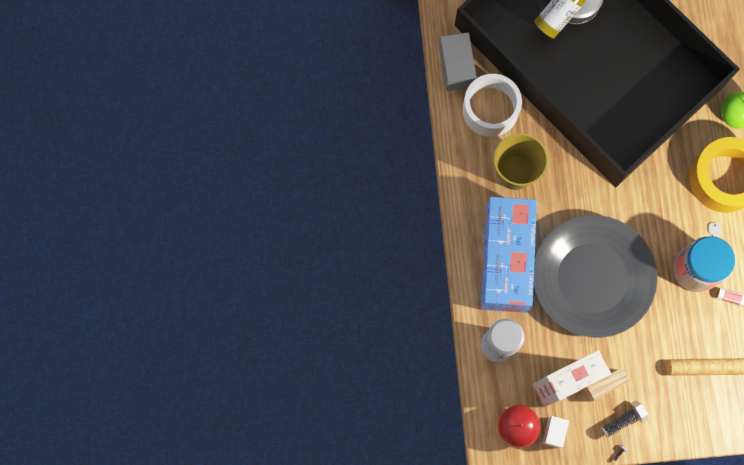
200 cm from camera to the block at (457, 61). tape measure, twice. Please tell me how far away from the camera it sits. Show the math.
Distance from the camera = 200.0 cm (your figure)
No estimate is needed, so the answer is 200.0 cm.
